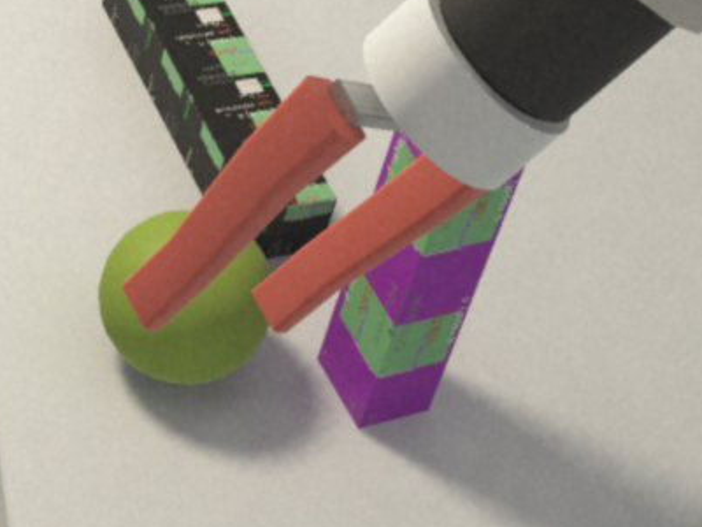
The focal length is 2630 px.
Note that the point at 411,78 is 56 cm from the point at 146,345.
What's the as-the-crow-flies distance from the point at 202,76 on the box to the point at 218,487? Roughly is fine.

About 33 cm.

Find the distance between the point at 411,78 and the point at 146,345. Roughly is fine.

56 cm.

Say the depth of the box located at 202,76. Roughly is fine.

About 188 cm.

